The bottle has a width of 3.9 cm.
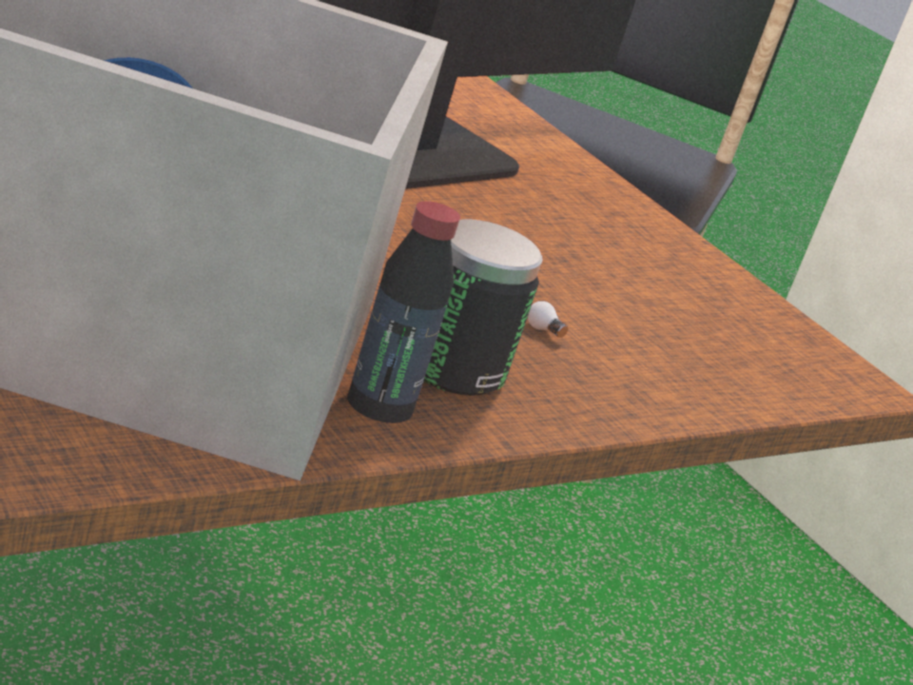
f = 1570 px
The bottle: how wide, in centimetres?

3.9

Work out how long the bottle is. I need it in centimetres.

13.1

